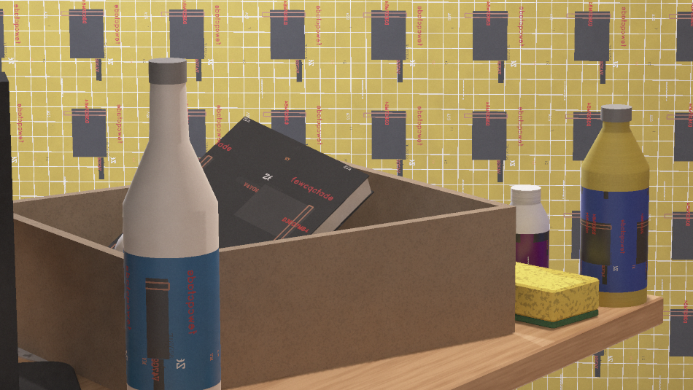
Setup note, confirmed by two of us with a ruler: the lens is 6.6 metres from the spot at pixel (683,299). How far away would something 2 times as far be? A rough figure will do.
That comes to 13.2 metres.
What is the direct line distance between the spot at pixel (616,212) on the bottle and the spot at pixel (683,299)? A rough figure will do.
I get 3.7 metres.
